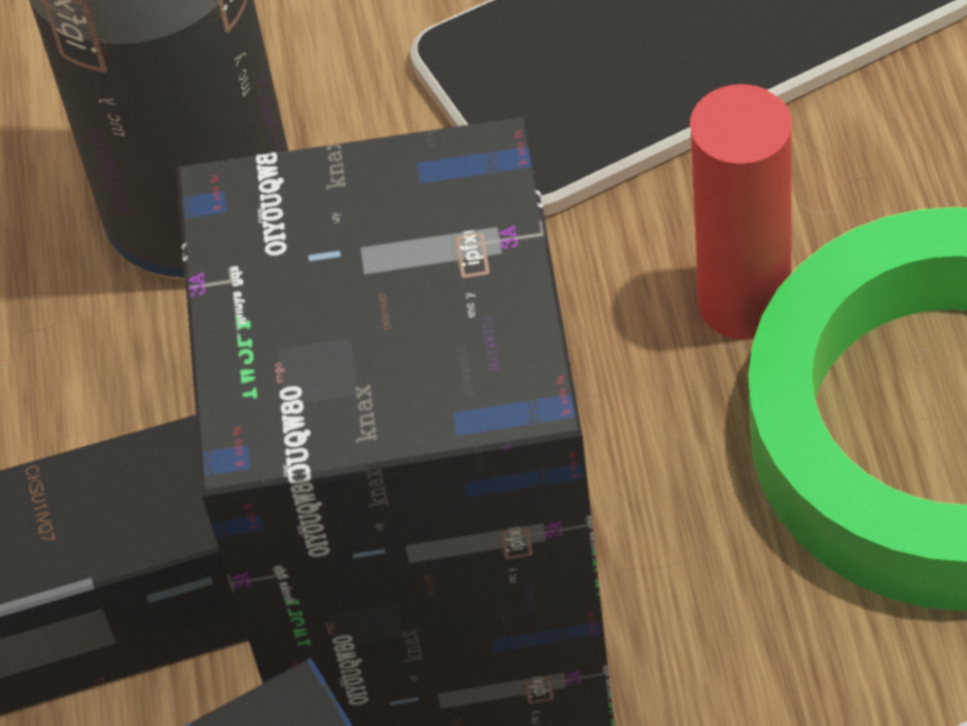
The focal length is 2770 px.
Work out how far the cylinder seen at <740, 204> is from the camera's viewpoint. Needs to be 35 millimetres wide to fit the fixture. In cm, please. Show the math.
Real size: about 2.4 cm
Opposite edges: (694, 212), (790, 212)
Size in pixels = 790 - 694 = 96 px
Distance = focal length * real size / size in pixels = 2770 * 2.4 / 96 = 69.2 cm
